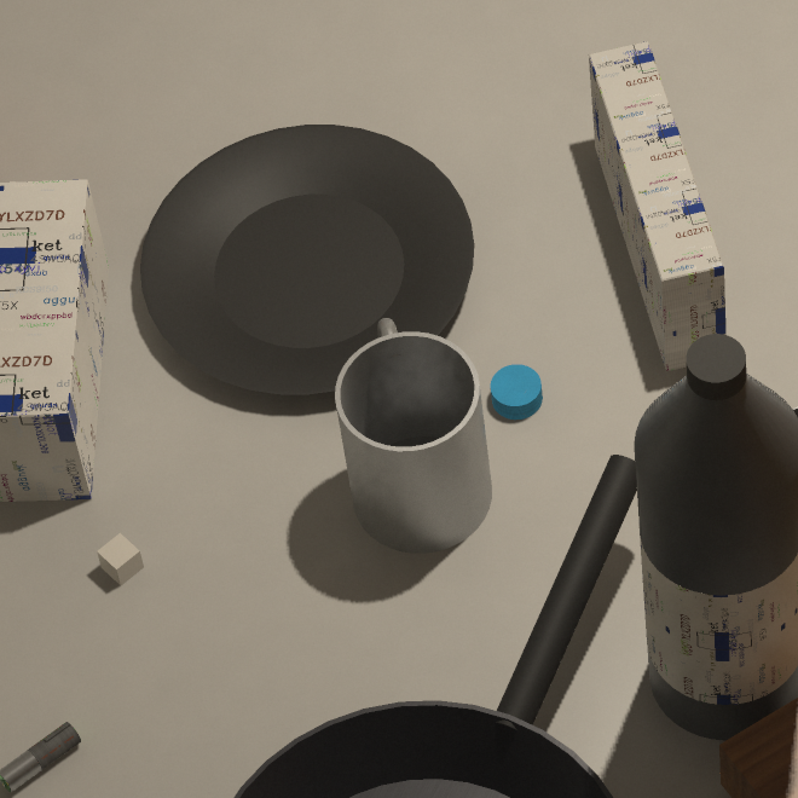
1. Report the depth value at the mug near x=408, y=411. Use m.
2.34 meters
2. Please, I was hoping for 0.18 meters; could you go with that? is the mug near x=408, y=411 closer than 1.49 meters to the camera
no
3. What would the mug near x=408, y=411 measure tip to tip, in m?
0.13 meters
